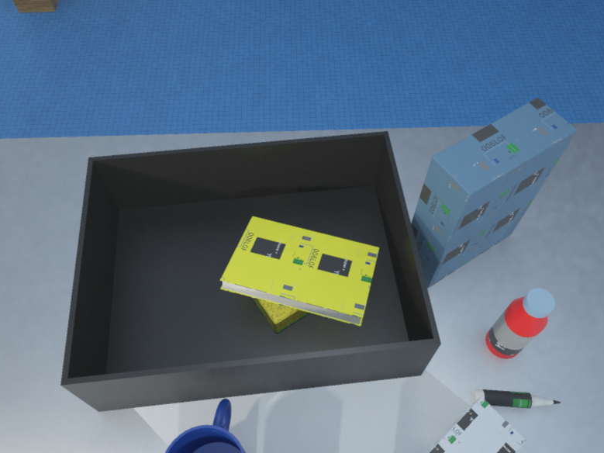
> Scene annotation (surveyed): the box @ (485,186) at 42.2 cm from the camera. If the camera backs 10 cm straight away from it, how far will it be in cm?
52.2 cm.
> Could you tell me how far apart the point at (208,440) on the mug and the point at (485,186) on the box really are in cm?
31.5 cm.
